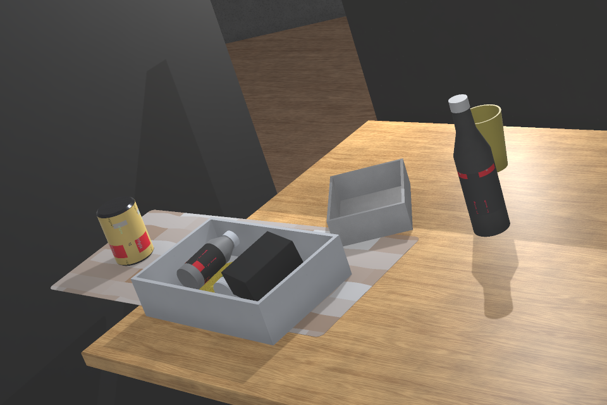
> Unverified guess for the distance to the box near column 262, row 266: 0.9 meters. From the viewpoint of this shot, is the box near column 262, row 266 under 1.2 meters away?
No.
